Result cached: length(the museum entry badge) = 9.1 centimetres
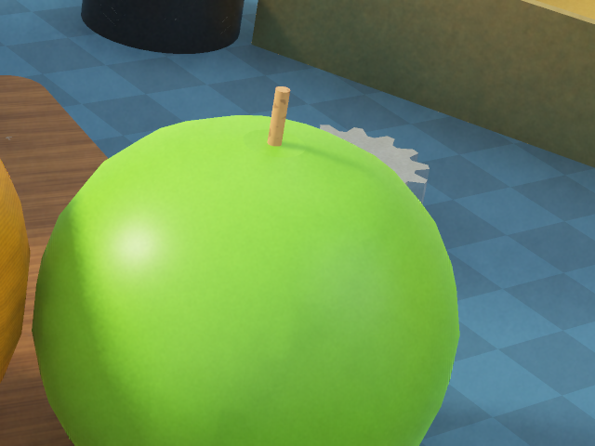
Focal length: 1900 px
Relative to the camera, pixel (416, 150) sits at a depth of 51 centimetres.
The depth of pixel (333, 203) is 31.7 centimetres.
